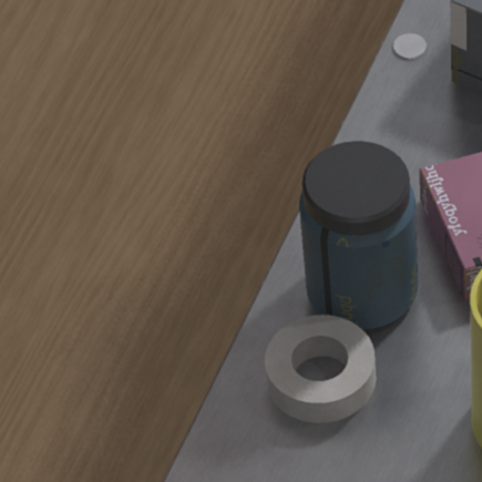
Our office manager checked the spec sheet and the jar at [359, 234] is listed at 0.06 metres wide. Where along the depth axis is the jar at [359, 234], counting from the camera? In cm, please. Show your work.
True size ≈ 6.0 cm (your figure)
Endpoints: (301, 237), (415, 232)
Size in the image = √((415 - 301)² + (237 - 232)²) = 114 px
Focal length ≈ 2820 px
Depth = focal length × true size / size in the image = 2820 × 6.0 / 114 = 148.4 cm
